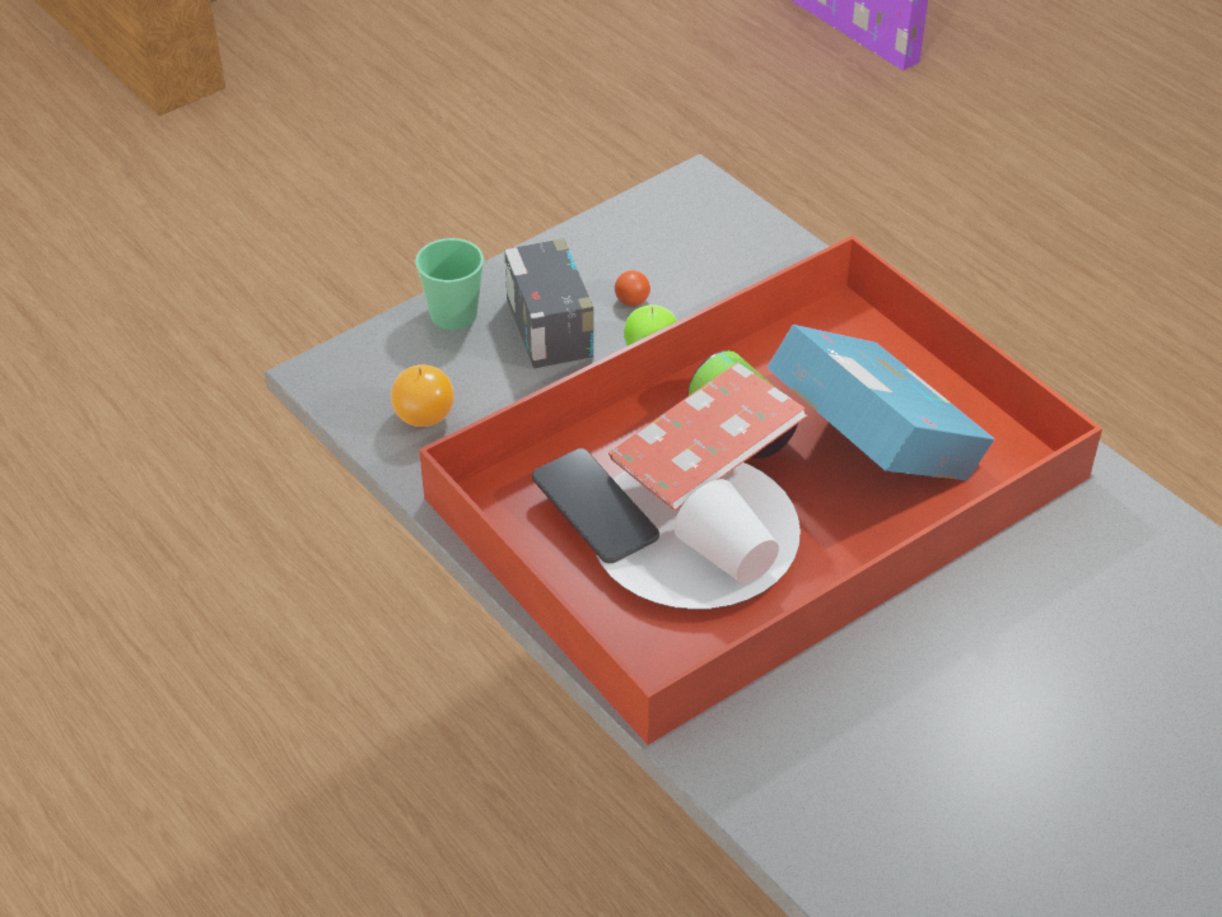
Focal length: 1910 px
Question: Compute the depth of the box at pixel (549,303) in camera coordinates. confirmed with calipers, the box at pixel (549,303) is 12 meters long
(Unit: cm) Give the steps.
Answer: 12 meters can't be right, so I'll go by the picture.
True span ≈ 14.5 cm
Endpoints: (538, 244), (561, 362)
Span in pixels = √((561 − 538)² + (362 − 244)²) = 120 px
Depth = focal length × true span / span in pixels = 1910 × 14.5 / 120 = 230.8 cm
